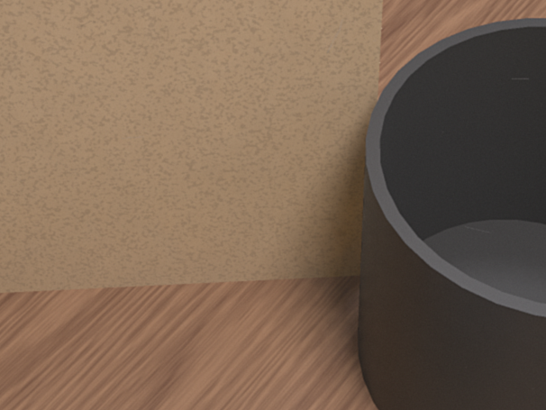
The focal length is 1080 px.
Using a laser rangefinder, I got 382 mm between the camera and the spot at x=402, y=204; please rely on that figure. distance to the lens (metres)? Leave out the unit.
0.382
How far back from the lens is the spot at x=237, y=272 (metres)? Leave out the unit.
0.409
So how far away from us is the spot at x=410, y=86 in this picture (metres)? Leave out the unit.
0.335
